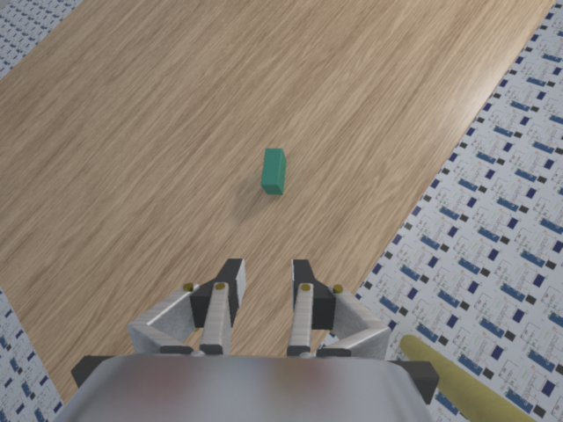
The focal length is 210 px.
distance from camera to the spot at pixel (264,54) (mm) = 391
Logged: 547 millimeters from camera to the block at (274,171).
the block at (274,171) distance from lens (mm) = 547
